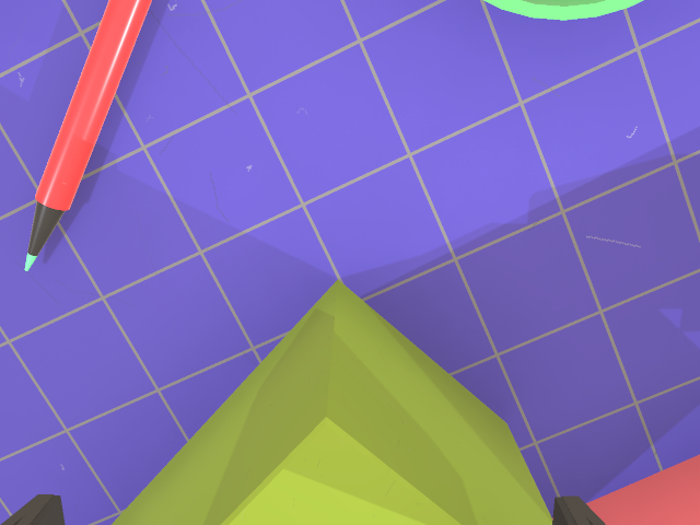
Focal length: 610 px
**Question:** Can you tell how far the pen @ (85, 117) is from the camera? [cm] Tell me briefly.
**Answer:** I'd say 16 cm.

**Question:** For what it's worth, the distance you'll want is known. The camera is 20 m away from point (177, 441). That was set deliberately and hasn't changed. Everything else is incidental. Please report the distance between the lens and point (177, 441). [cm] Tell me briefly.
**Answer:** It looks closer to 20 cm, so I'd double-check that 20 m.

